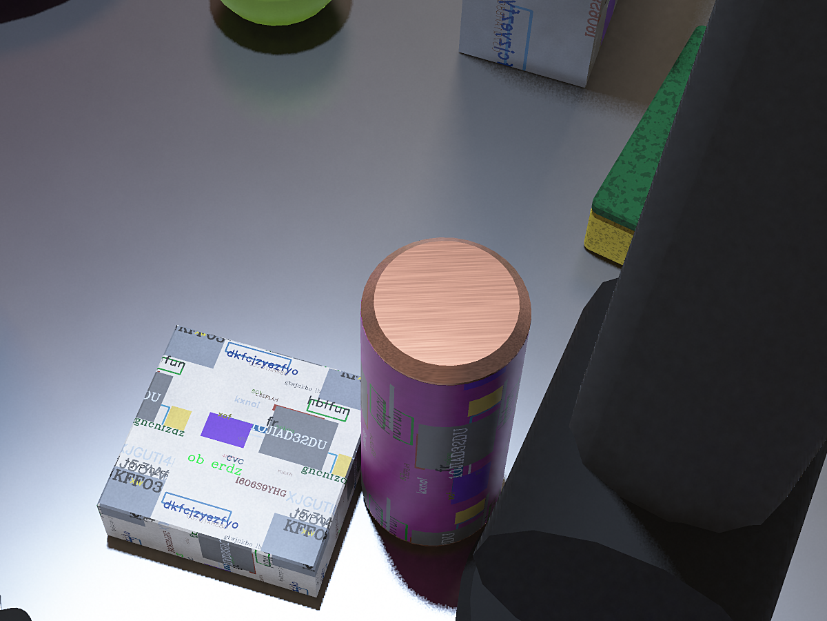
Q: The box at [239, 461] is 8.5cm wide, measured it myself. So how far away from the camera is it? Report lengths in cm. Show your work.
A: True span = 8.5 cm (given)
Endpoints: (132, 425), (353, 491)
Span in pixels = √((353 - 132)² + (491 - 425)²) = 231 px
Focal length ≈ 1580 px
Depth = focal length × true span / span in pixels = 1580 × 8.5 / 231 = 58.1 cm
